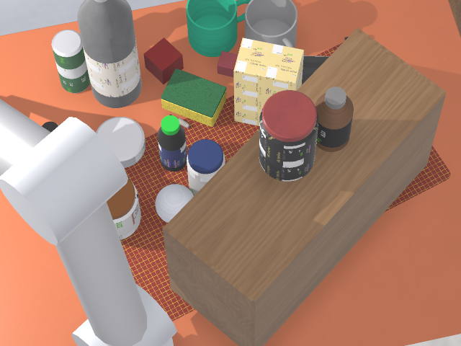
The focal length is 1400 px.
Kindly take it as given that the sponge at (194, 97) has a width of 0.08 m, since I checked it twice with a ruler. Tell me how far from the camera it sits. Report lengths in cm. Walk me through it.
True span = 8.0 cm (your figure)
Opposite edges: (186, 117), (201, 78)
Apparent span = sqrt((201 - 186)^2 + (117 - 78)^2) = 42 px
Depth = focal length * true span / apparent span = 1400 * 8.0 / 42 = 266.7 cm
